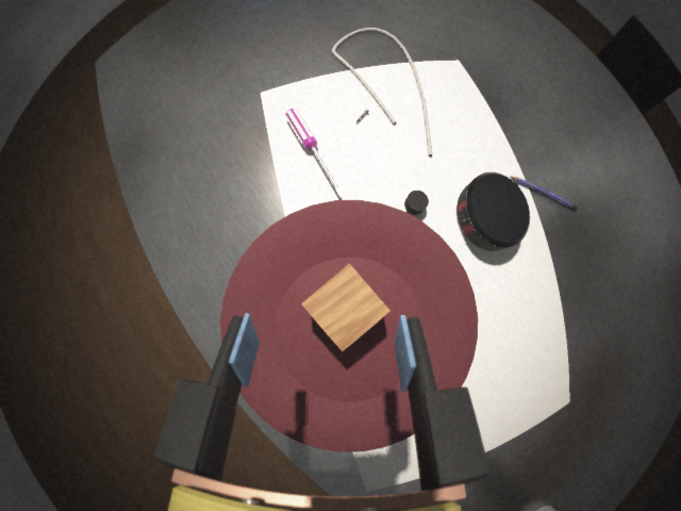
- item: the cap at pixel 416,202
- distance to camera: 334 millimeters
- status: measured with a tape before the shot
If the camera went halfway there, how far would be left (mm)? 167
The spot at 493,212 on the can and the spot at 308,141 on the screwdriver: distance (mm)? 270
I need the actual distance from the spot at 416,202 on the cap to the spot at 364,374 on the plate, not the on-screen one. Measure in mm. 234
